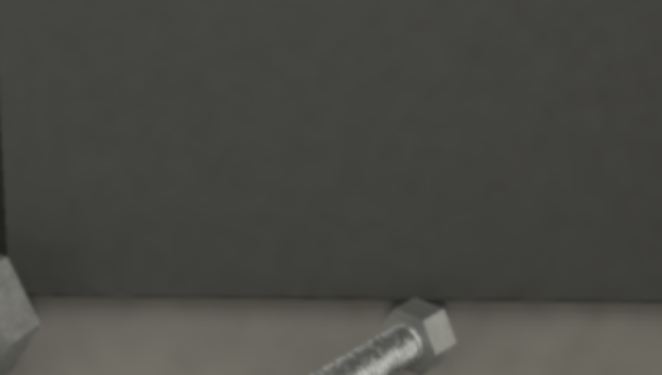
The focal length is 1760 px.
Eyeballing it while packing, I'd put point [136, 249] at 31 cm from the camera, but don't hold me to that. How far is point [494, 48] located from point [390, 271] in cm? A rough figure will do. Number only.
4

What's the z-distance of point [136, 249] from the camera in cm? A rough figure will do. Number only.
27

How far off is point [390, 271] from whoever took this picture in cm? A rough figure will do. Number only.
28

